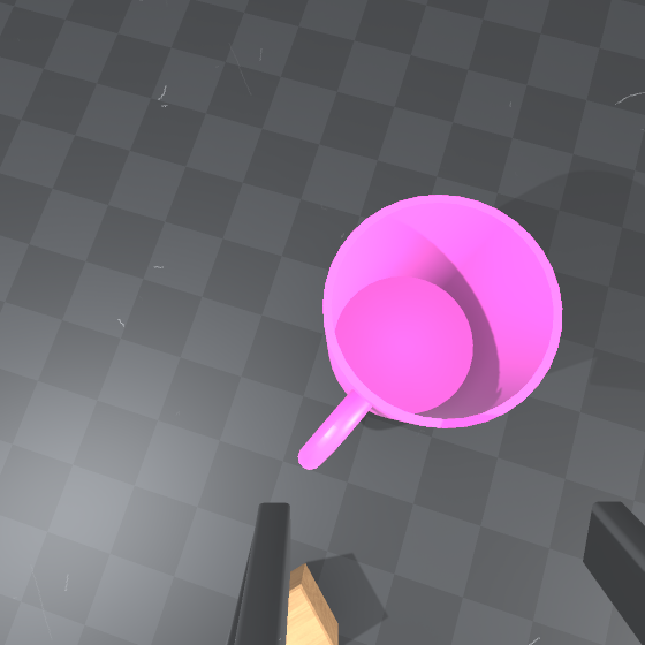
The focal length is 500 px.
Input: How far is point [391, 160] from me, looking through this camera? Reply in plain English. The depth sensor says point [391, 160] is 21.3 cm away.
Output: I'll go with the given 21.3 cm.
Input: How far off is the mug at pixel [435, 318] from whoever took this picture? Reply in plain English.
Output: 19.8 cm from the camera.
